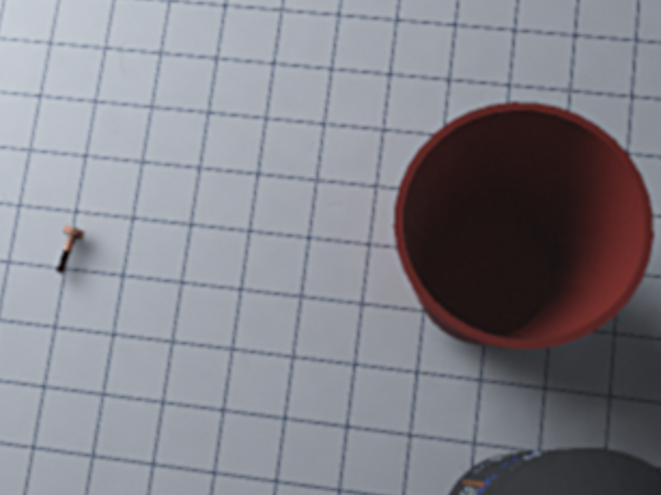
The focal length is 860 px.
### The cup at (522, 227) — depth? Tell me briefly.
The camera depth at the cup at (522, 227) is 38.4 cm.

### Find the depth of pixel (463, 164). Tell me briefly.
Pixel (463, 164) is at a depth of 33.8 cm.

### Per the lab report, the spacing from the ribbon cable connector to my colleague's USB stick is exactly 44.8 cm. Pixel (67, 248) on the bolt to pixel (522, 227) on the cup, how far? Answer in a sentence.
In the real scene, pixel (67, 248) on the bolt and pixel (522, 227) on the cup are separated by 20.2 cm, point to point.

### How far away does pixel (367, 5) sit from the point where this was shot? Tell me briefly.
The depth of pixel (367, 5) is 41.6 cm.

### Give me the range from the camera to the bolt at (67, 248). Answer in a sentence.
Relative to the camera, the bolt at (67, 248) sits at a depth of 38.3 cm.

